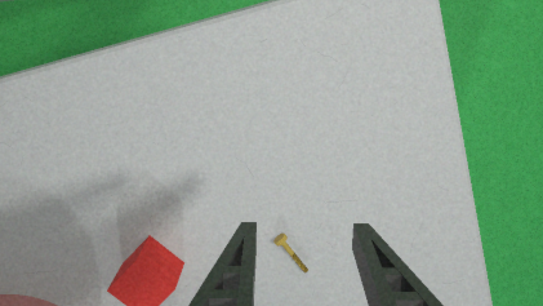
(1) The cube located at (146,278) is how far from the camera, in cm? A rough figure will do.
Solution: 26 cm
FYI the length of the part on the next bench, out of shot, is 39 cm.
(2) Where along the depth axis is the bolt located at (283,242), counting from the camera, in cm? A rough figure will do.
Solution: 27 cm
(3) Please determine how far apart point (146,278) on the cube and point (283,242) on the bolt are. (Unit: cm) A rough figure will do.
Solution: 7 cm
